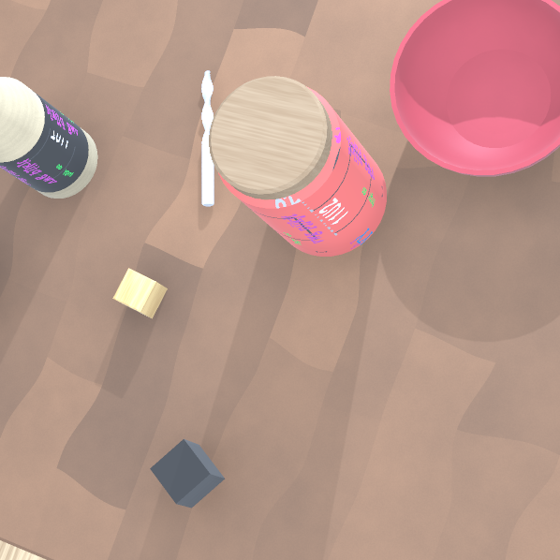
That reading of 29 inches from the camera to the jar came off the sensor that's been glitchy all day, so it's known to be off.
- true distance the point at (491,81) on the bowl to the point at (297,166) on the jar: 7 inches
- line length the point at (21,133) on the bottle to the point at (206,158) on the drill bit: 5 inches
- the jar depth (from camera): 32 inches
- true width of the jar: 3 inches
